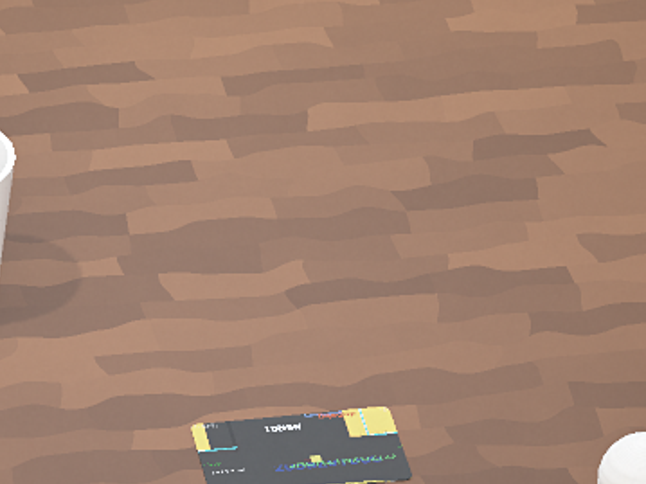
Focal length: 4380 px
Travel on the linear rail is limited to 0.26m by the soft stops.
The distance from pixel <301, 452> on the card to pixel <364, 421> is 0.04m.
